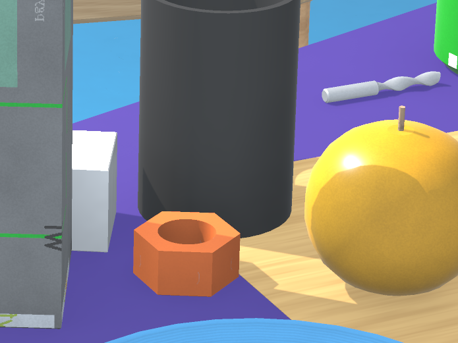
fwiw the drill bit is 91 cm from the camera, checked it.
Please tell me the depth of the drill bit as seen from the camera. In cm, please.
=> In camera coordinates, the drill bit has a depth of 91 cm.
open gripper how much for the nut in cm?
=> The width of the nut is 3.3 cm.
